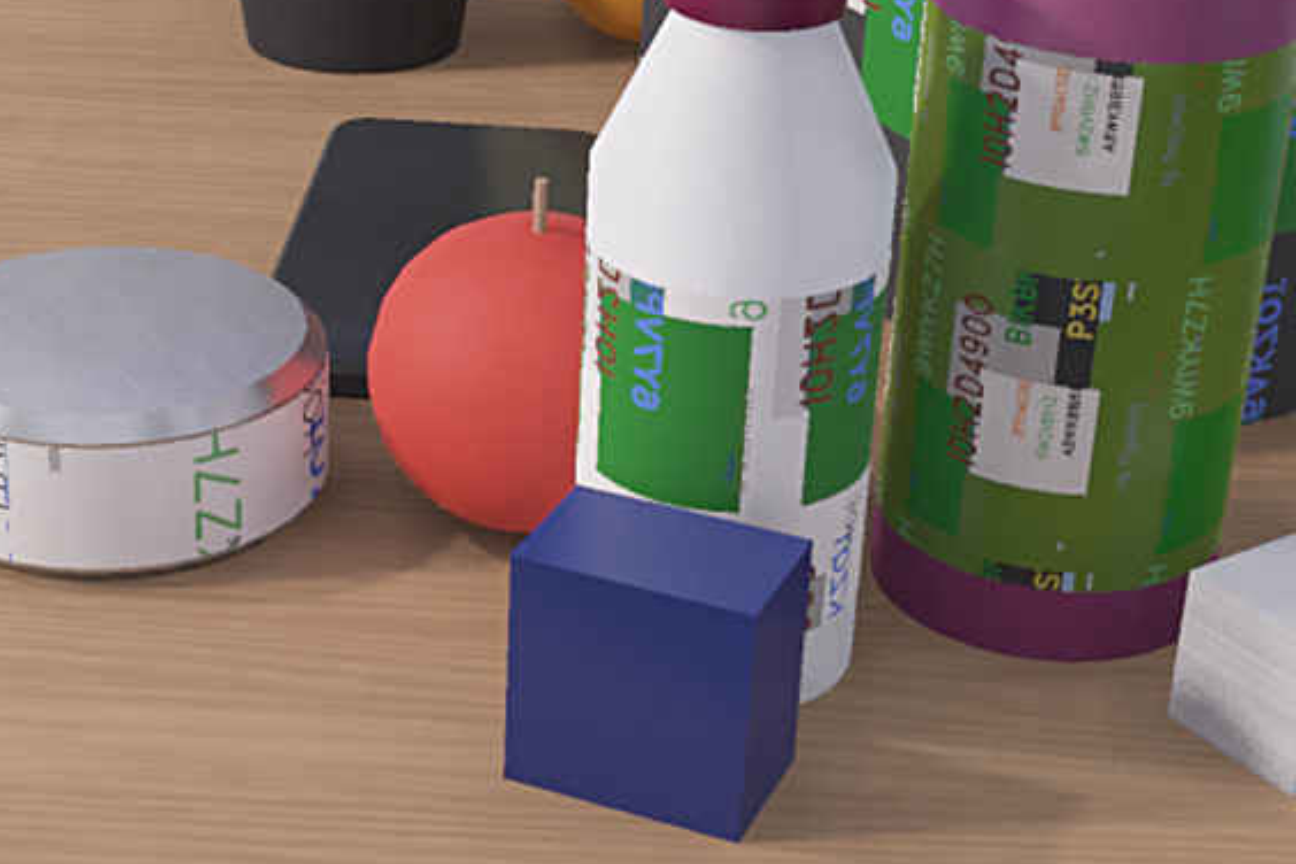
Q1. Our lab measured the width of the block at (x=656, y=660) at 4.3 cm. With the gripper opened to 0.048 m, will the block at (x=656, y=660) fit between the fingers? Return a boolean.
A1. True

